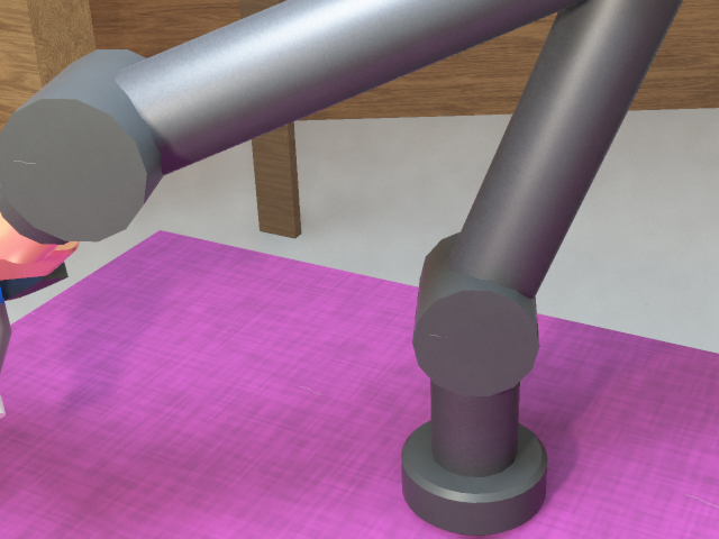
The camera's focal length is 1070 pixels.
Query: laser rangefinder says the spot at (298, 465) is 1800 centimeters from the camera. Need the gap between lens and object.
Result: That 1800 centimeters doesn't fit this picture. I'd estimate 78 centimeters.
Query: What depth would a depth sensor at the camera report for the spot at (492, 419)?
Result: 68.6 centimeters
